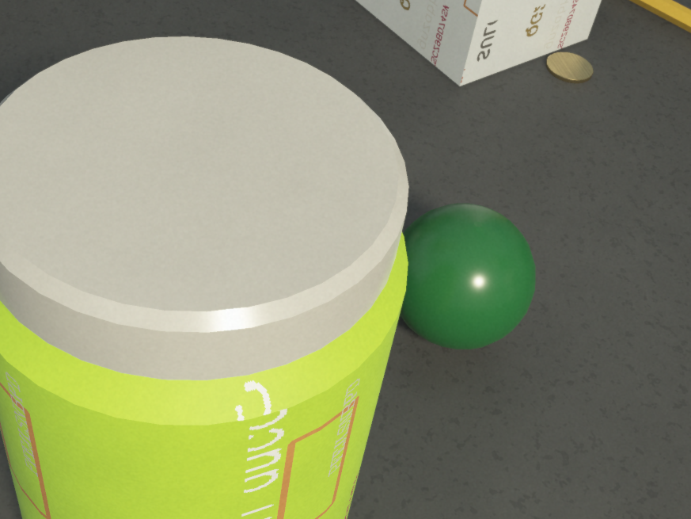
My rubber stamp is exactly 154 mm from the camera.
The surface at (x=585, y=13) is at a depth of 400 mm.
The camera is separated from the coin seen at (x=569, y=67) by 395 mm.
